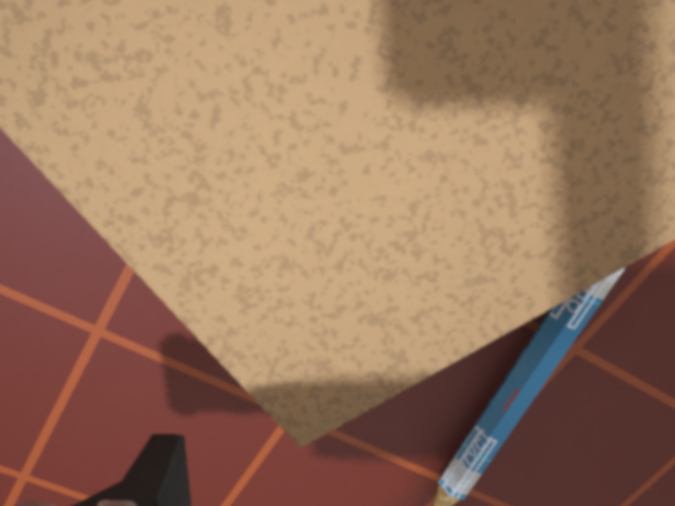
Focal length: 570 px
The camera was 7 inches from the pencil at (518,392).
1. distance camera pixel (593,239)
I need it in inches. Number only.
4
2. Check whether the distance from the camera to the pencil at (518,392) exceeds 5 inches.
Yes.
